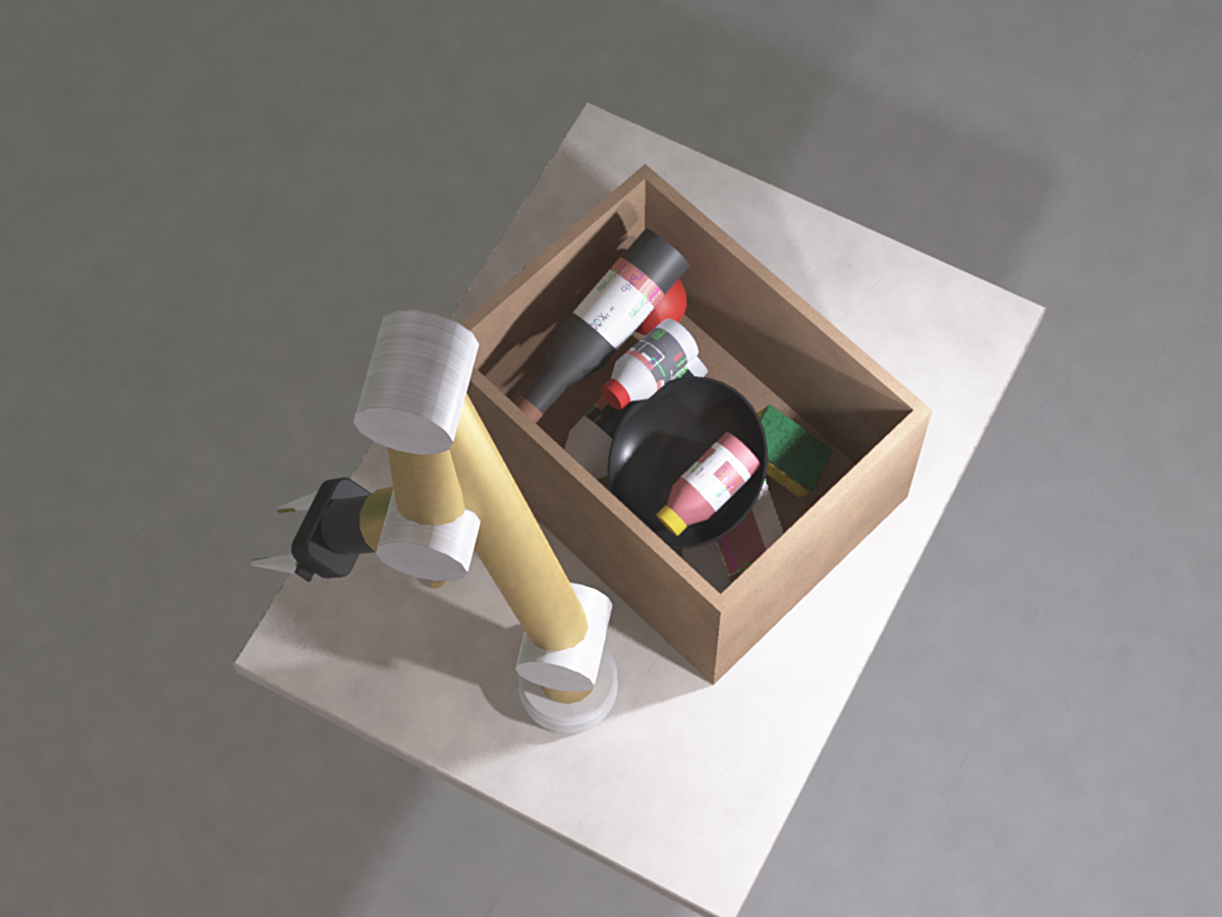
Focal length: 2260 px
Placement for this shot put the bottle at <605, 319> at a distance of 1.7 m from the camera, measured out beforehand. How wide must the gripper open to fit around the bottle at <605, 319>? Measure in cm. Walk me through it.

Depth: about 170.0 cm, as given
Edges: (574, 310), (618, 347)
Apparent size = sqrt((618 - 574)^2 + (347 - 310)^2) = 57 px
Real size = depth * apparent size / focal length = 170.0 * 57 / 2260 = 4.3 cm
